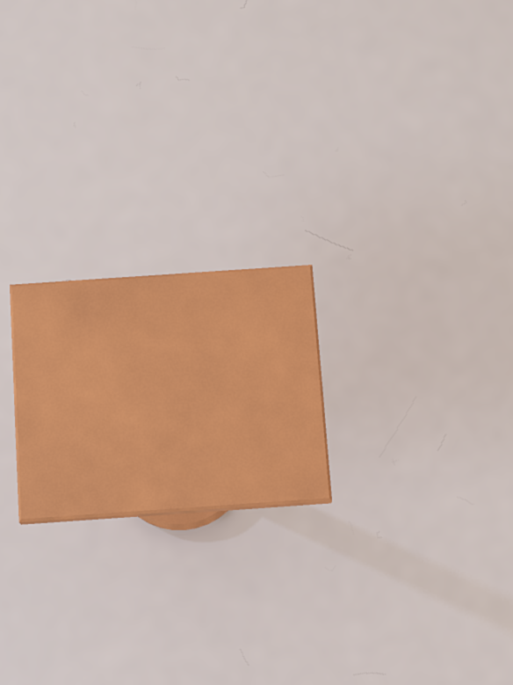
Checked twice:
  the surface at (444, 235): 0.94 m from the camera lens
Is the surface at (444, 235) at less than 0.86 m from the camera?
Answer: no
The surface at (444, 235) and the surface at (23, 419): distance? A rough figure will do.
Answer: about 0.31 m
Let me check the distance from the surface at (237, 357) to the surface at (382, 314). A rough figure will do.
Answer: about 0.21 m
